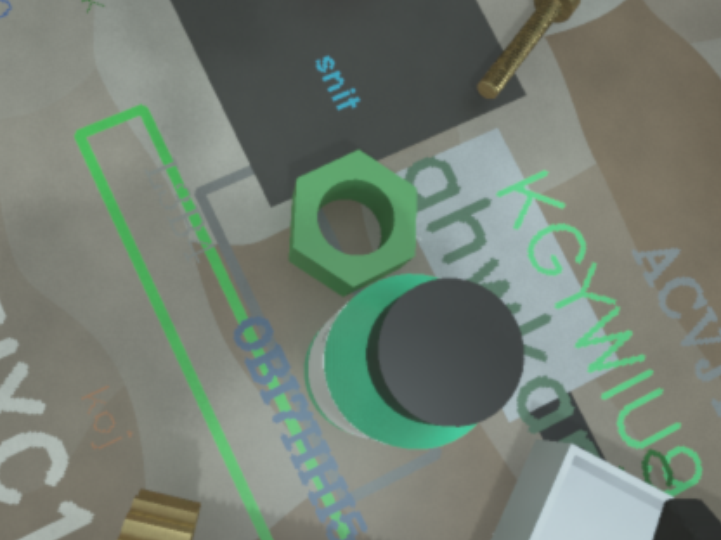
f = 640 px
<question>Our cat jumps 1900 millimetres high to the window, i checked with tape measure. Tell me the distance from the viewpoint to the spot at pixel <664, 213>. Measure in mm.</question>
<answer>247 millimetres.</answer>
